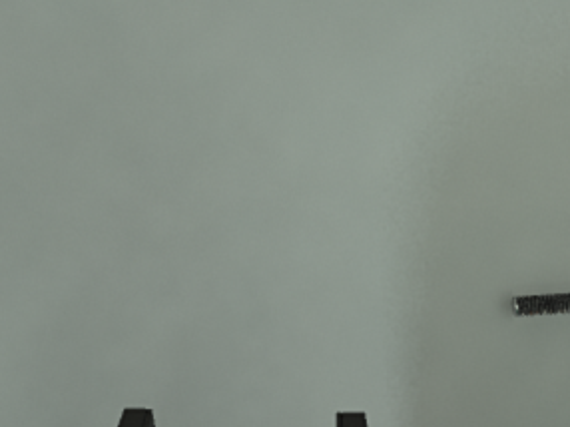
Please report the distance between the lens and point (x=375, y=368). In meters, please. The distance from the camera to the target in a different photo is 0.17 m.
about 0.216 m

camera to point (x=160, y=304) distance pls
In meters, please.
about 0.221 m

